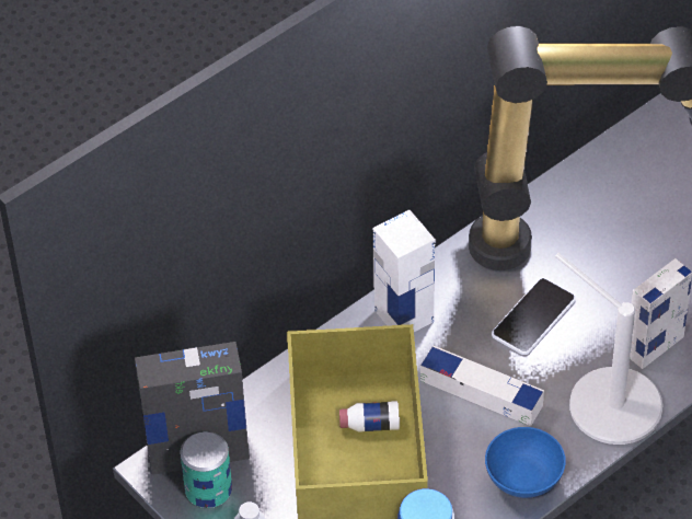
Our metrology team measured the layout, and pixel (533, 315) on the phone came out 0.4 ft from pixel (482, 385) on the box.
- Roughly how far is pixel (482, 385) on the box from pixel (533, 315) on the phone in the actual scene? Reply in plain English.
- The stated value is 0.4 ft.
